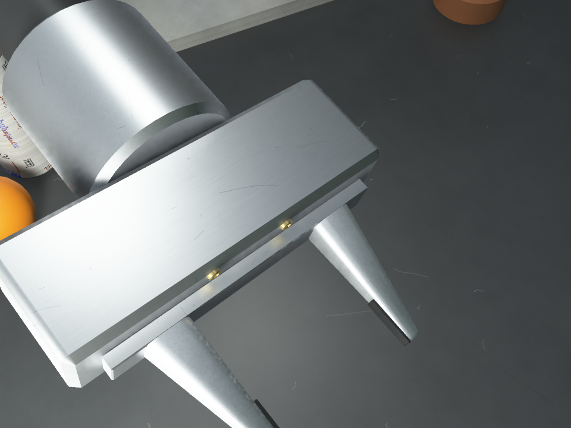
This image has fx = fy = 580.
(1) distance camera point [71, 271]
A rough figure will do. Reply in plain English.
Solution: The camera is 0.18 m from point [71, 271].
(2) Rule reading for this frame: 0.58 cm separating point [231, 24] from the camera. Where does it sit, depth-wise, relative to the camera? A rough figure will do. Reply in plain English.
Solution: That 0.58 cm doesn't fit this picture. I'd estimate 0.58 m.
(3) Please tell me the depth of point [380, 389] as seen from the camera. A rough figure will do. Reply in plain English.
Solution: The depth is 0.42 m.
